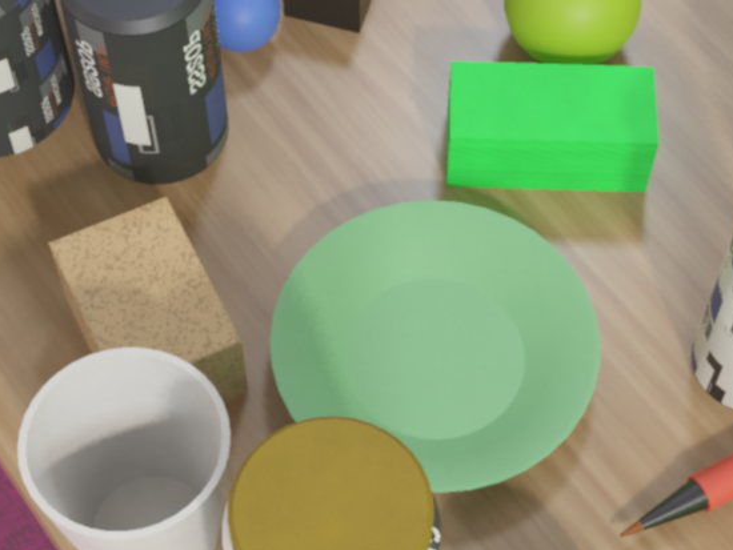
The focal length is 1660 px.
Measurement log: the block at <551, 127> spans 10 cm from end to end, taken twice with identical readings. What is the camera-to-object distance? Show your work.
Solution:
Real span = 10.0 cm, as given
Edge pixels: (446, 123), (657, 129)
Span in the image = √((657 − 446)² + (129 − 123)²) = 211 px
Distance = focal length × real span / span in the image = 1660 × 10.0 / 211 = 78.7 cm
